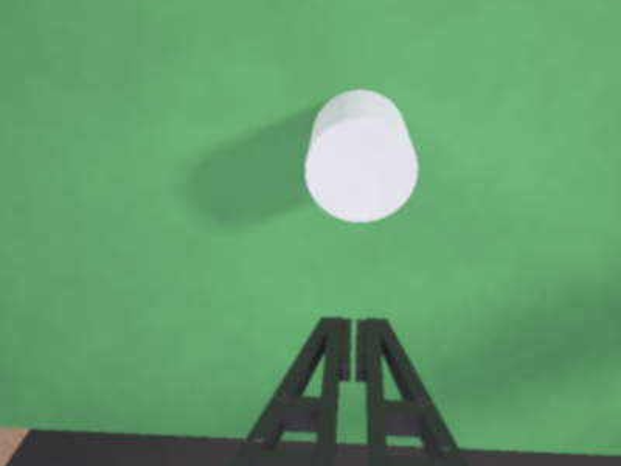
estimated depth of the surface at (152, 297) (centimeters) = 27.5
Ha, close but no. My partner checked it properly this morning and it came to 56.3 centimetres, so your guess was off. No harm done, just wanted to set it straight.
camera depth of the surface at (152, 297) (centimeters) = 56.3
